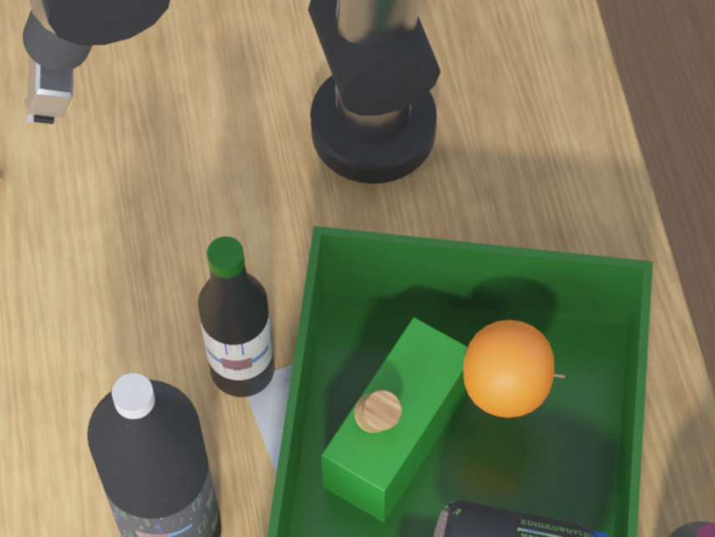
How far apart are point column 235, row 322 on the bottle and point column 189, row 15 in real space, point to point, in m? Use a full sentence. In the real scene, point column 235, row 322 on the bottle and point column 189, row 15 are separated by 0.45m, point to point.
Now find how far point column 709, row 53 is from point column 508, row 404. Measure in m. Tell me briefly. Straight-line distance, point column 508, row 404 to point column 709, row 53: 1.39m.
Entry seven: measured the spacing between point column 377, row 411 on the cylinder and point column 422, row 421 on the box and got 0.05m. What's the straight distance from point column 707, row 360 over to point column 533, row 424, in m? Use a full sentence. In the real scene, point column 707, row 360 and point column 533, row 424 are separated by 0.95m, point to point.
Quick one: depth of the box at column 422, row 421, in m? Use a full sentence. The scene depth at the box at column 422, row 421 is 1.59m.
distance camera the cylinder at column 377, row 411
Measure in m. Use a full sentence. The depth of the cylinder at column 377, row 411 is 1.56m.
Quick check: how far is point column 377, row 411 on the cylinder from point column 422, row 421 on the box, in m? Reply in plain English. Straight-line distance, point column 377, row 411 on the cylinder to point column 422, row 421 on the box: 0.05m.
